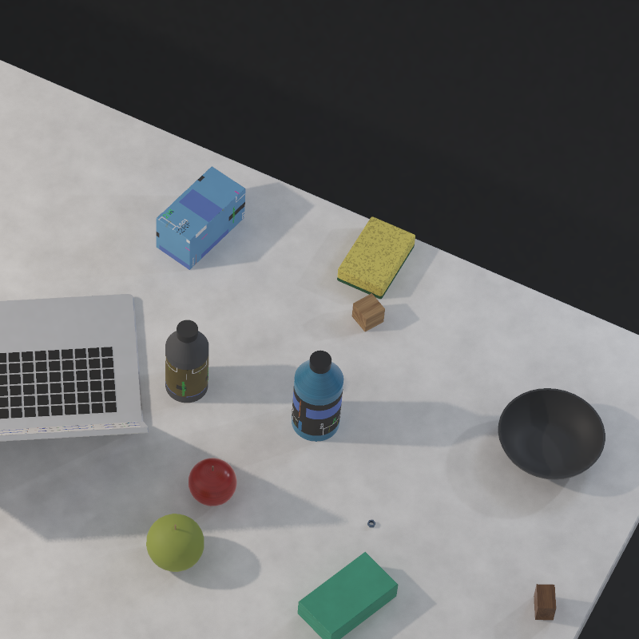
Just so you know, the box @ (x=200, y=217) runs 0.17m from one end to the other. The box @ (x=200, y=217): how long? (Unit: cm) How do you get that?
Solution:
True size ≈ 17.0 cm (from the question)
There's nothing to calculate: the length is 17.0 cm.
